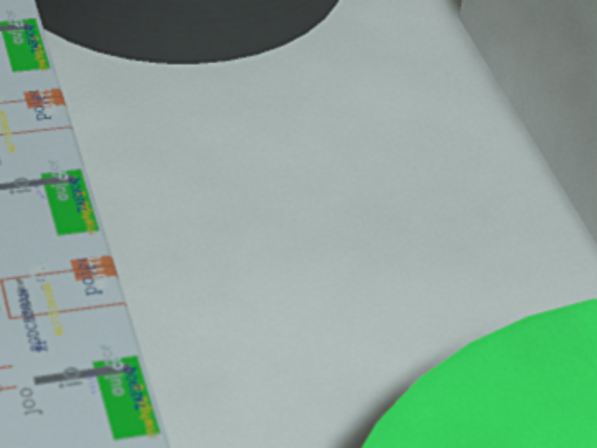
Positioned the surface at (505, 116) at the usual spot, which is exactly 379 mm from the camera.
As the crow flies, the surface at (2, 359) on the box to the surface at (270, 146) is 114 mm.
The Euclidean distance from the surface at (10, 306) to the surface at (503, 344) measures 87 mm.
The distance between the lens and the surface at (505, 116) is 379 mm.
